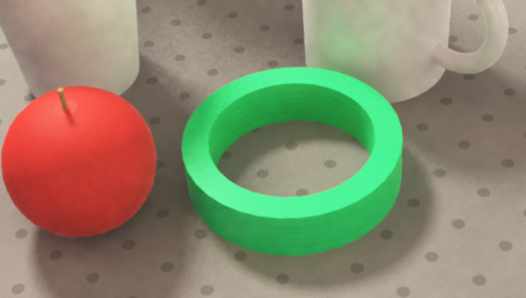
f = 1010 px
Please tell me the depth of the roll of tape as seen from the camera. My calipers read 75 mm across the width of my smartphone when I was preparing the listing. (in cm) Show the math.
True size ≈ 9.6 cm
Endpoints: (184, 165), (401, 157)
Size in pixels = sqrt((401 - 184)^2 + (165 - 157)^2) = 217 px
Distance = focal length * true size / size in pixels = 1010 * 9.6 / 217 = 44.7 cm
